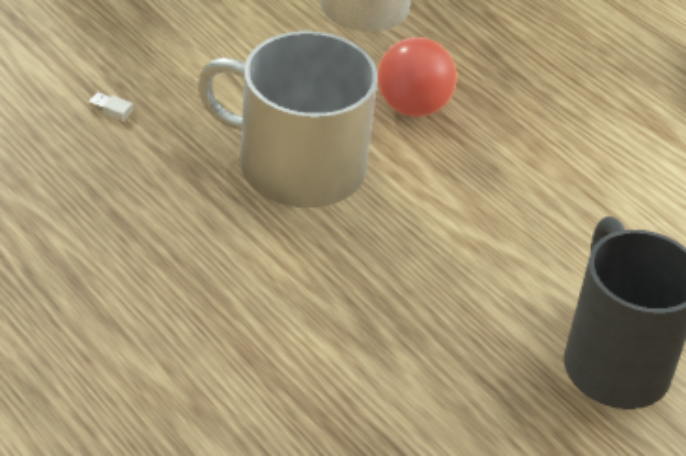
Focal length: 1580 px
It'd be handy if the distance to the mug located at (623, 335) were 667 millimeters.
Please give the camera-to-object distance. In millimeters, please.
The distance between the lens and the mug located at (623, 335) is 908 millimeters.

